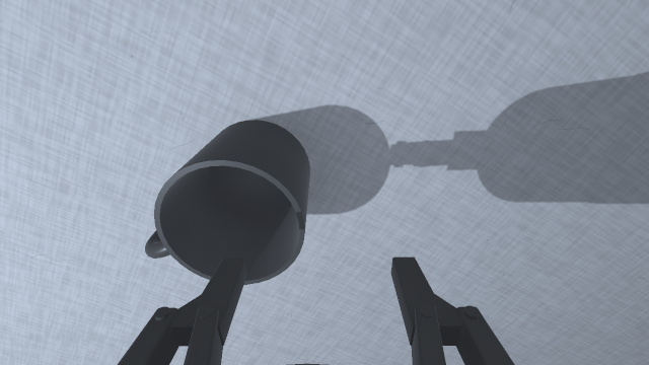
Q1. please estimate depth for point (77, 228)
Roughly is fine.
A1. Close to 0.26 meters.

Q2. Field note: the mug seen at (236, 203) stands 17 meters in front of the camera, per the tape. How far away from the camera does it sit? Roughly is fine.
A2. 17 meters can't be right. It looks like about 0.24 meters.

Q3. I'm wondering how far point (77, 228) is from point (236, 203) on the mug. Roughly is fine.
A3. 0.15 meters

